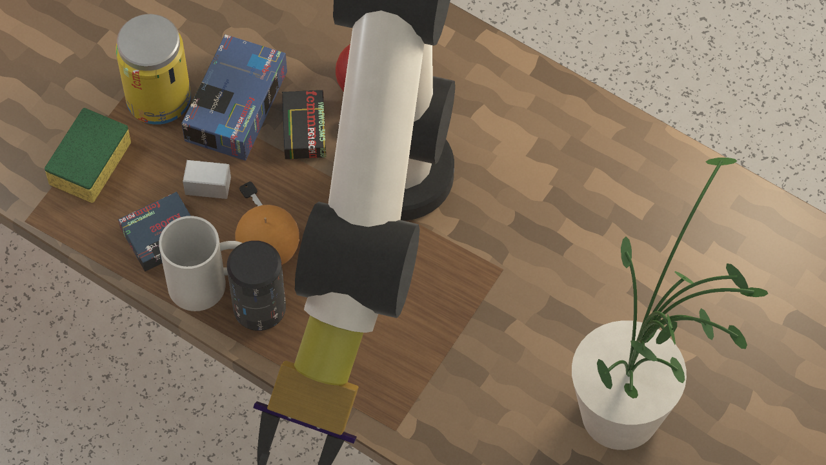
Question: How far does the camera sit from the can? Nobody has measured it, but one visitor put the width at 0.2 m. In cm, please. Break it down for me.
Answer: Actual size ≈ 6.4 cm
Edges: (230, 289), (283, 281)
Size in the image = √((283 - 230)² + (289 - 281)²) = 54 px
Focal length ≈ 2240 px
Distance from the camera = focal length · actual size / size in the image = 2240 · 6.4 / 54 = 265.5 cm
